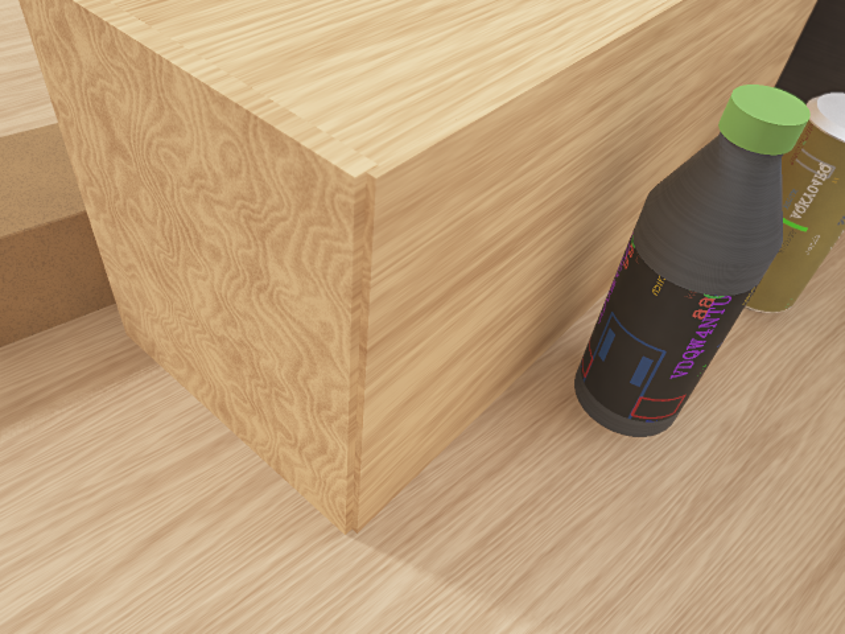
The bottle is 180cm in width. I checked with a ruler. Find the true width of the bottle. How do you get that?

180cm can't be right, so I'll go by the picture.
Depth ≈ 31.6 cm
Opposite edges: (636, 224), (752, 293)
Size in pixels = √((752 - 636)² + (293 - 224)²) = 135 px
Focal length ≈ 710 px
True size = depth × size in pixels / focal length = 31.6 × 135 / 710 = 6.0 cm
